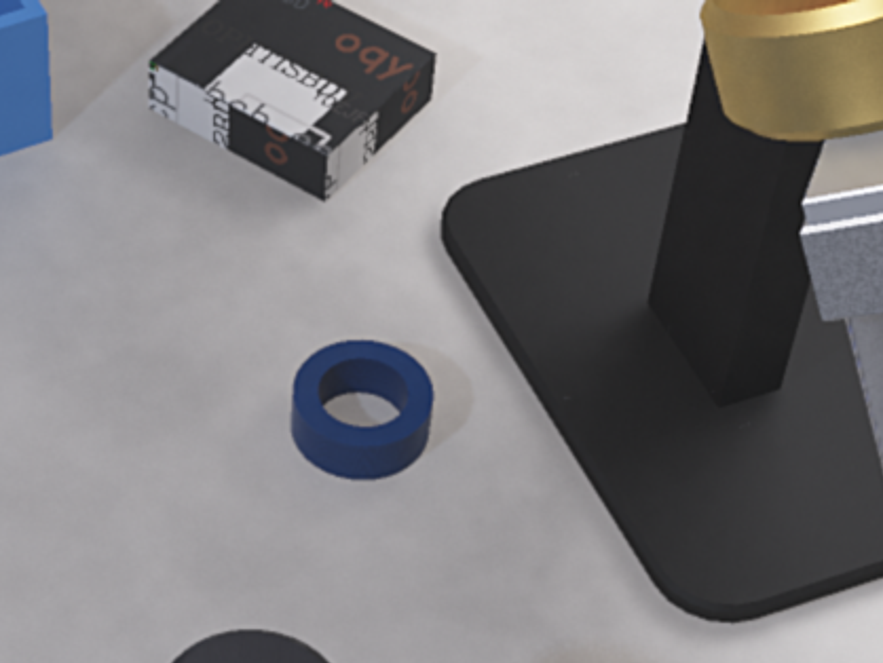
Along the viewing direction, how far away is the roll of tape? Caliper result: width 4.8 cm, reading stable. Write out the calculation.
Real span = 4.8 cm, as given
Endpoints: (293, 405), (430, 414)
Apparent span = sqrt((430 - 293)**2 + (414 - 405)**2) = 137 px
Focal length ~ 2660 px
Depth = focal length * real span / apparent span = 2660 * 4.8 / 137 = 93.2 cm
